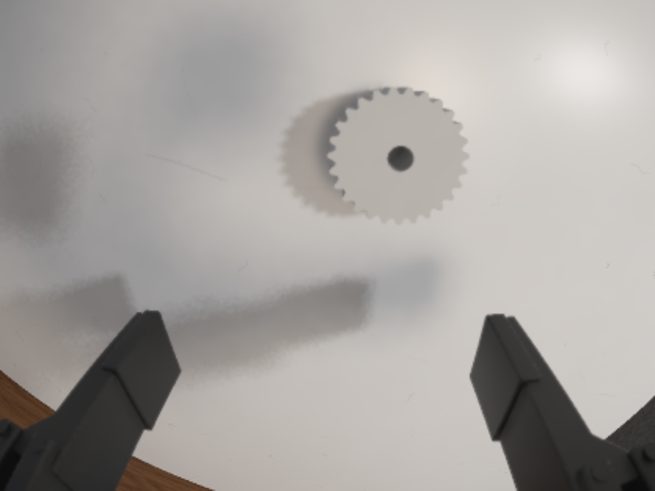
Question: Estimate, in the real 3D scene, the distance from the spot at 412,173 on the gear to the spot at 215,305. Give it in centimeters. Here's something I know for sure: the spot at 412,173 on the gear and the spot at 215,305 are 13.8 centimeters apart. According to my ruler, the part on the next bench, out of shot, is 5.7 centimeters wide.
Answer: 13.8 centimeters

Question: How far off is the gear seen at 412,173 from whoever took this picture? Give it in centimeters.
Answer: approx. 13.3 centimeters

